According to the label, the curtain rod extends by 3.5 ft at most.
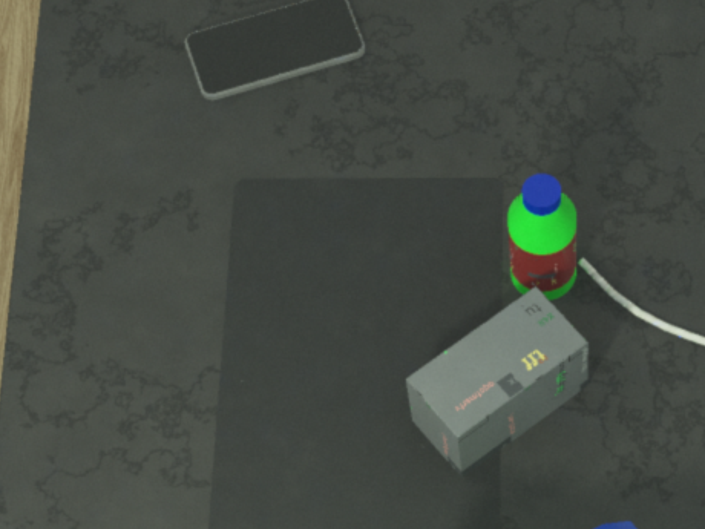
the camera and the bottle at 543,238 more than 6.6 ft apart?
No
